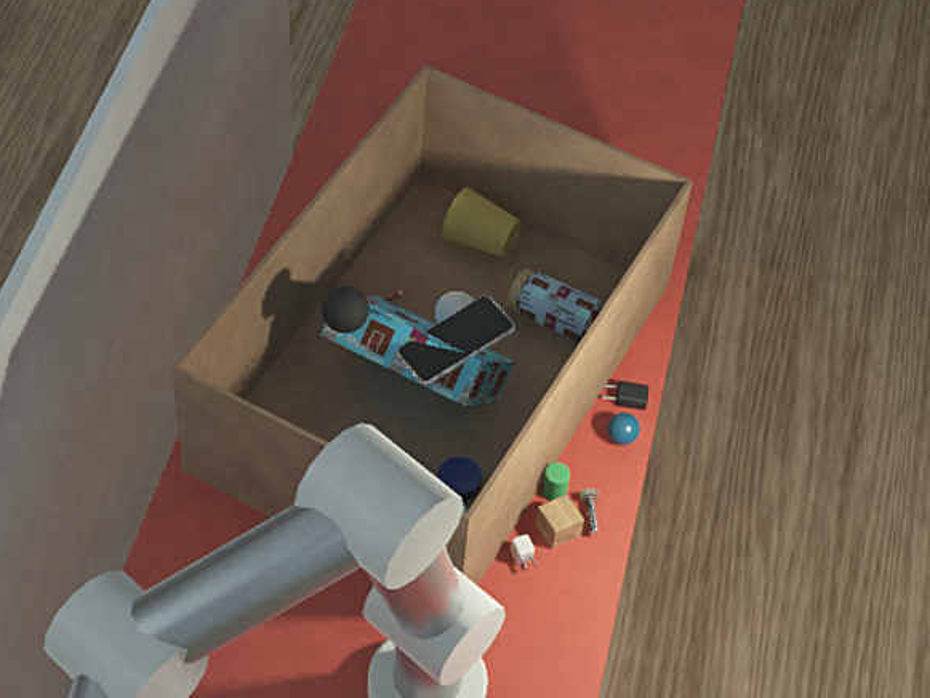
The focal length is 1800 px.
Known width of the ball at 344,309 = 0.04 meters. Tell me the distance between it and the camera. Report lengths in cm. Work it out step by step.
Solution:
Actual span: about 4.0 cm (your figure)
Edges: (322, 308), (368, 308)
Span in pixels = 368 - 322 = 46 px
Distance from the camera = focal length * actual span / span in pixels = 1800 * 4.0 / 46 = 156.5 cm
